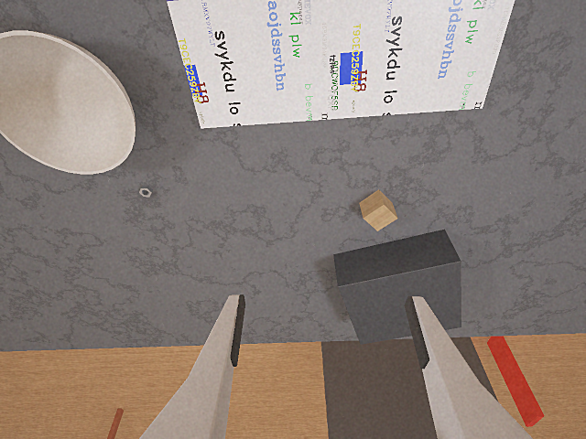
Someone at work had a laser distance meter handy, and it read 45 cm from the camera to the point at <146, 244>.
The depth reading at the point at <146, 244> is 45 cm.
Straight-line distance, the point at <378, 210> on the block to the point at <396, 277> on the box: 9 cm.
